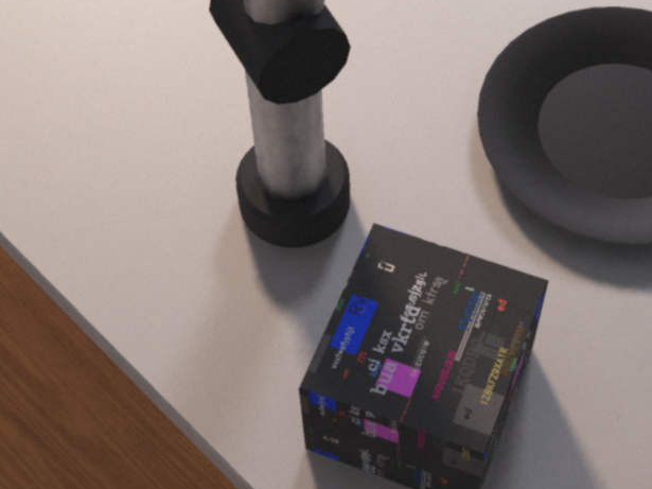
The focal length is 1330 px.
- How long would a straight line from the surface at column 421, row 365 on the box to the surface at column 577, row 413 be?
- Approximately 138mm.
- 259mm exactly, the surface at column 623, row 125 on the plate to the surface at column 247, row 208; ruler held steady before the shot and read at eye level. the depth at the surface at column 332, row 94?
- Approximately 904mm.
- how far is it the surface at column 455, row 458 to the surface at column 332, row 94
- Approximately 305mm.
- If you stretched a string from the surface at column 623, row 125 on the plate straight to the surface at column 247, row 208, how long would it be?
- 259mm.
